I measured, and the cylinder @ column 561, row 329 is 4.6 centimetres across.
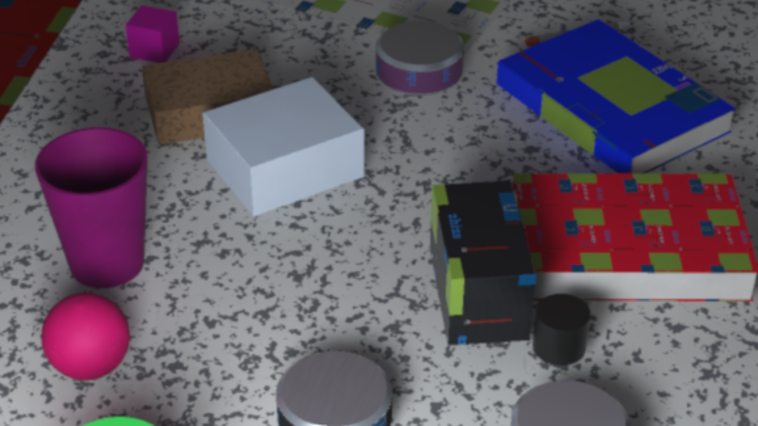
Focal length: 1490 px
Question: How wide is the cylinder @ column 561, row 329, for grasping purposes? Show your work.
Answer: Real span ≈ 4.6 cm (as stated)
No estimate is needed, so the answer is 4.6 cm.
